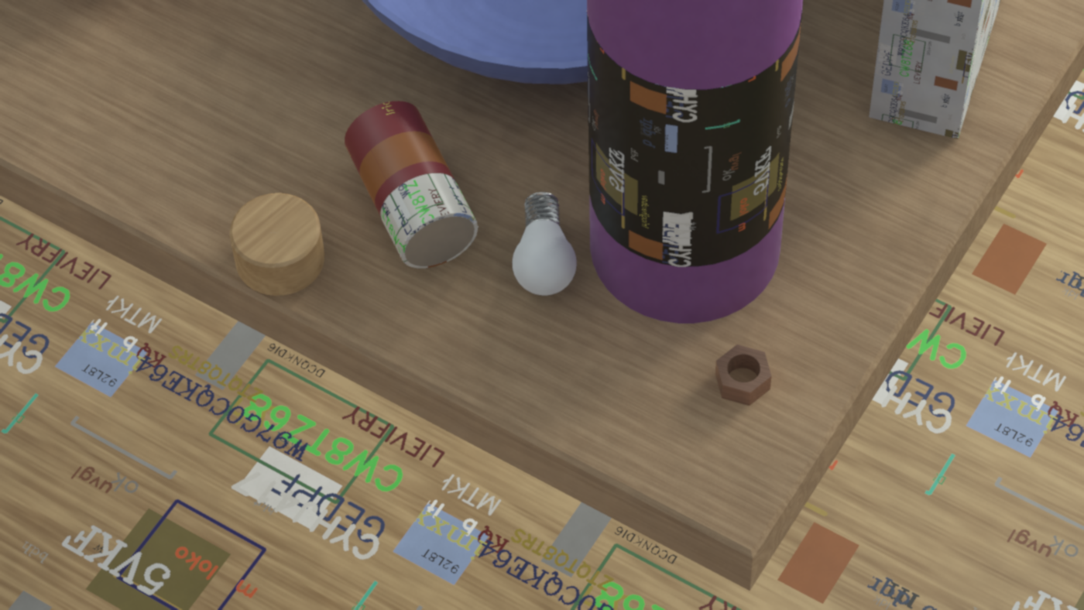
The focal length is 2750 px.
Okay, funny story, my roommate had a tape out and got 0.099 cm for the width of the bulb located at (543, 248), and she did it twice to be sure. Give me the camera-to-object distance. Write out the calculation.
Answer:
0.099 cm can't be right, so I'll go by the picture.
Real size ~ 2.0 cm
Edge pixels: (522, 239), (573, 250)
Size in pixels = sqrt((573 - 522)**2 + (250 - 239)**2) = 52 px
Depth = focal length * real size / size in pixels = 2750 * 2.0 / 52 = 105.8 cm
